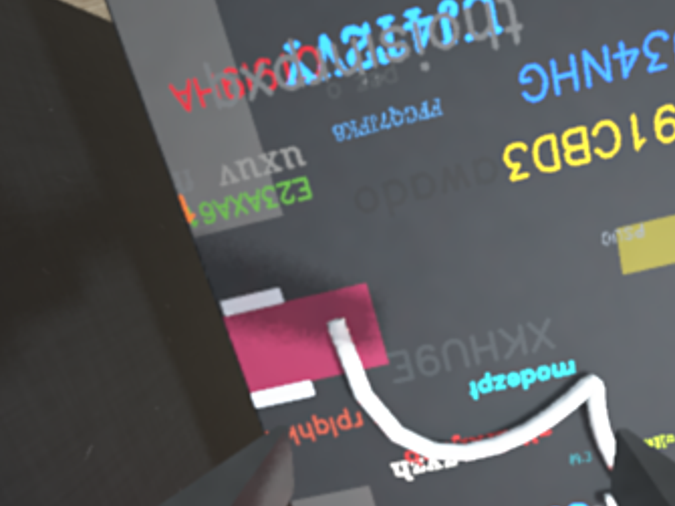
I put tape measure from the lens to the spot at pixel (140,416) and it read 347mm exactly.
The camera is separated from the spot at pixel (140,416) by 347mm.
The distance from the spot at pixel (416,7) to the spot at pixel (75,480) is 266mm.
